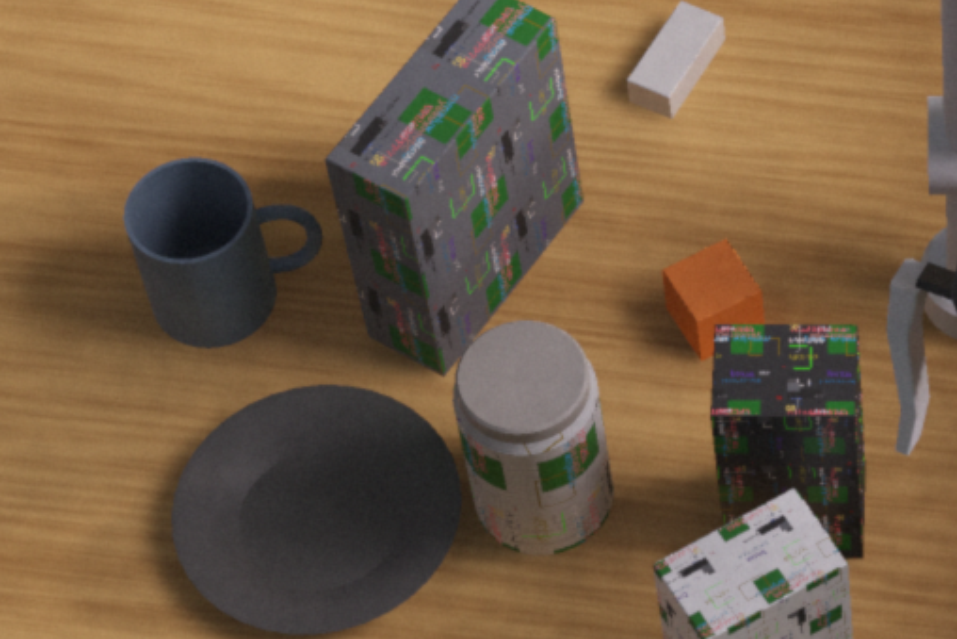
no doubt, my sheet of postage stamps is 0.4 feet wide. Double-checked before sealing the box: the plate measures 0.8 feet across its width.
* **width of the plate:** 0.8 feet
